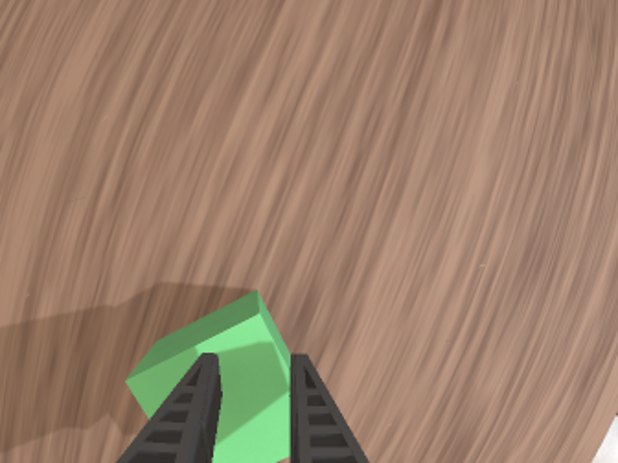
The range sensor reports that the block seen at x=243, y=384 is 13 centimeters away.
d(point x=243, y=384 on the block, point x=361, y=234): 9 centimeters
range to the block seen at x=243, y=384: 13 centimeters
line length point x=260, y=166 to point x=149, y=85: 6 centimeters
